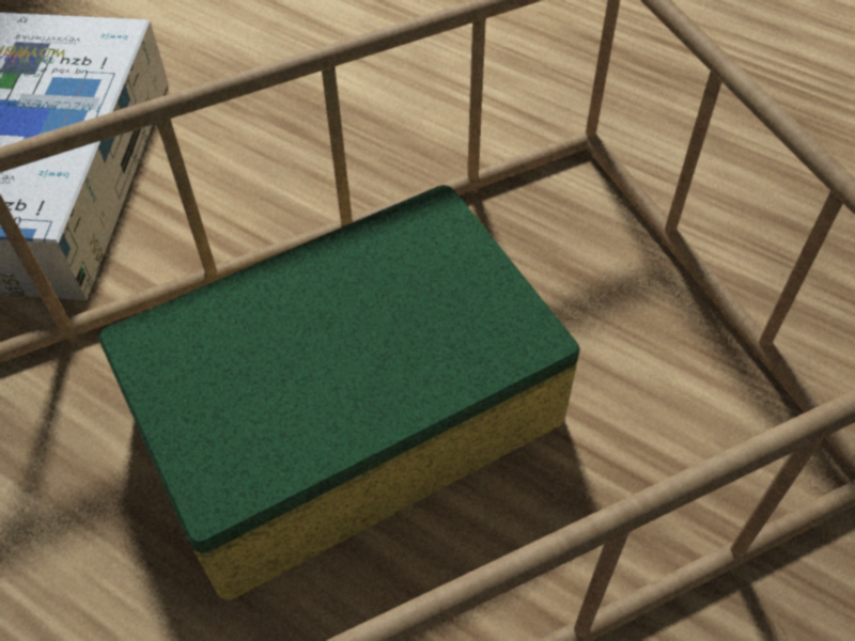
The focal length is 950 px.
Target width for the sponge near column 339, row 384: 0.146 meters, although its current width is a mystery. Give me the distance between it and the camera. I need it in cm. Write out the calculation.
Actual size ≈ 10.9 cm
Endpoints: (157, 469), (523, 275)
Size in the image = sqrt((523 - 157)^2 + (469 - 275)^2) = 414 px
Distance from the camera = focal length * actual size / size in the image = 950 * 10.9 / 414 = 25.0 cm
